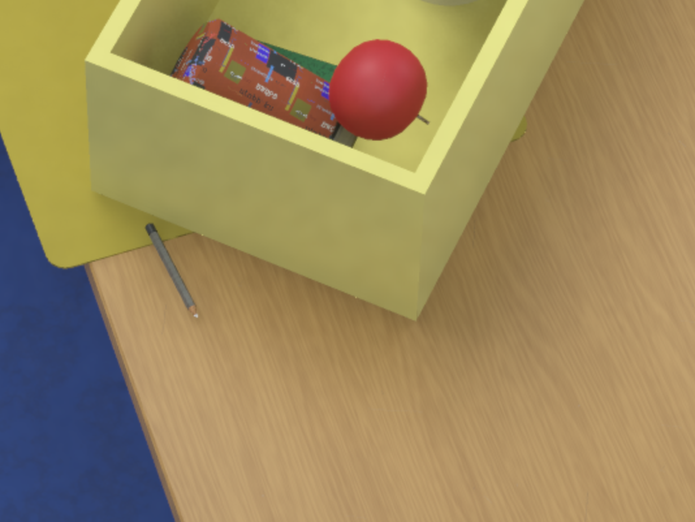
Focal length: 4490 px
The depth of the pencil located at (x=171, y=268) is 3.24 m.
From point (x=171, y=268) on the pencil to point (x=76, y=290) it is 1.07 m.
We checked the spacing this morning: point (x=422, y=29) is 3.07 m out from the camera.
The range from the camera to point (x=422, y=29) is 3.07 m.
